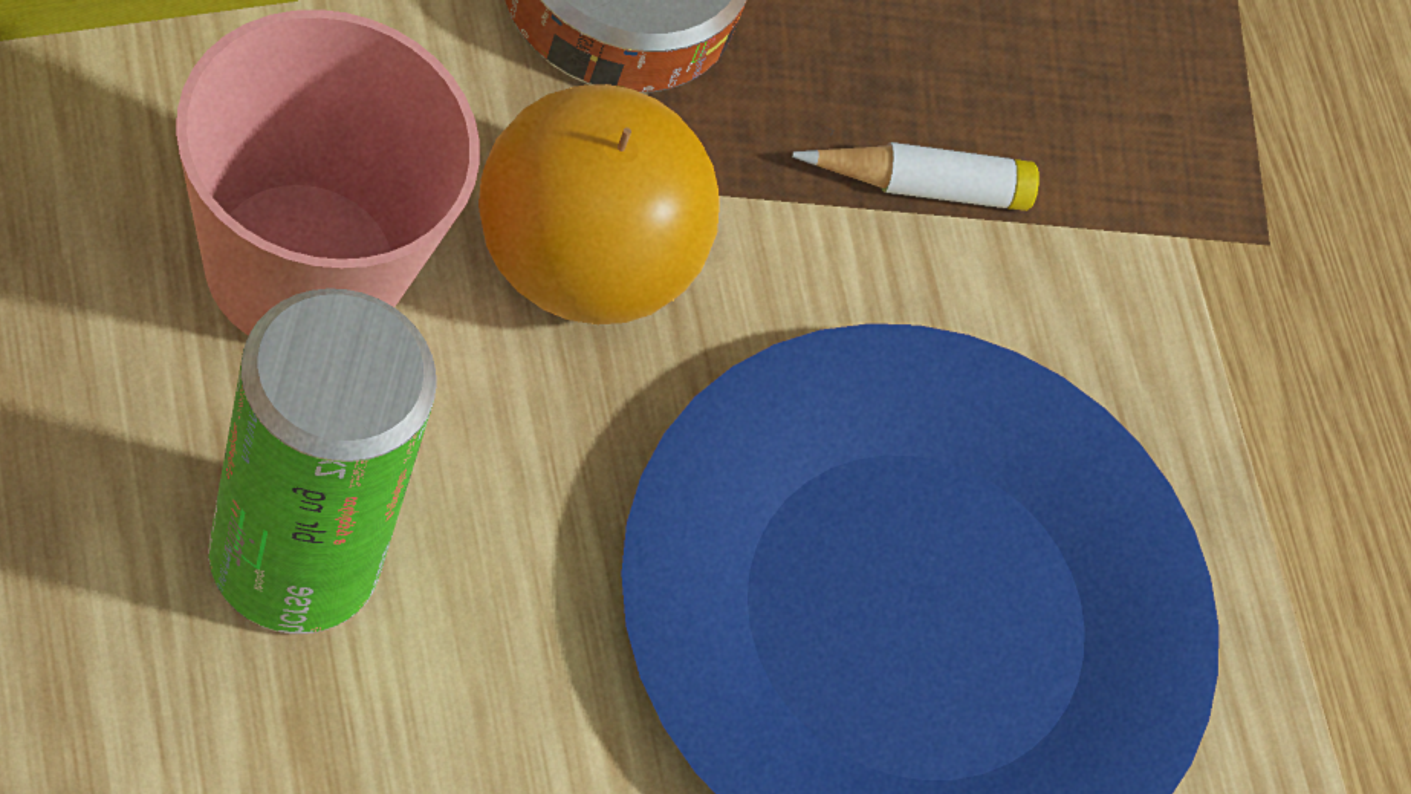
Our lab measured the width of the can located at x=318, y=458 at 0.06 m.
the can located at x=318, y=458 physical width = 0.06 m.
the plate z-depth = 1.143 m.
